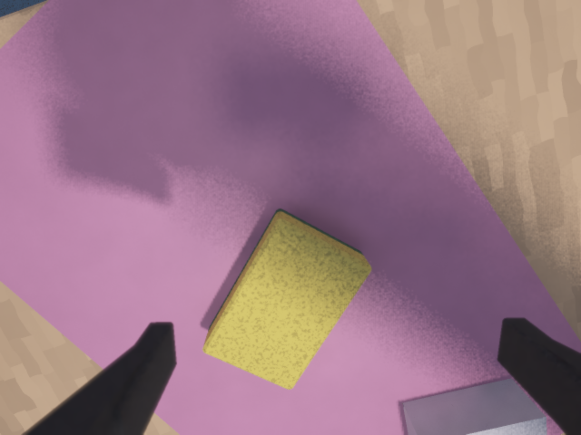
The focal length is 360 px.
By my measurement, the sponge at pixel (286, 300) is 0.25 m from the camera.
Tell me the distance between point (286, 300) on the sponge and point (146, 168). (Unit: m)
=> 0.133 m
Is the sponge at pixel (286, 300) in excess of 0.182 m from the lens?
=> yes
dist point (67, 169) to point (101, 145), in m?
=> 0.03 m
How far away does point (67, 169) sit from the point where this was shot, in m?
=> 0.249 m
